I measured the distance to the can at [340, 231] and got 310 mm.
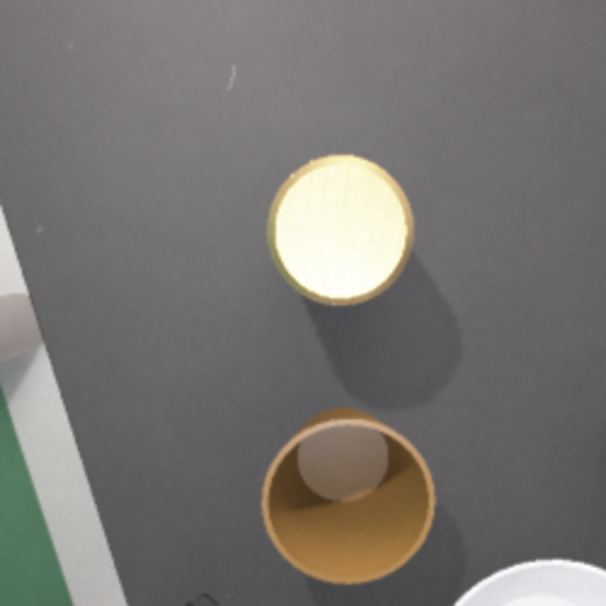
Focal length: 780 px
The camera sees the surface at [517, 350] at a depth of 420 mm.
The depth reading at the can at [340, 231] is 310 mm.
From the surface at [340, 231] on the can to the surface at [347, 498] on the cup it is 178 mm.
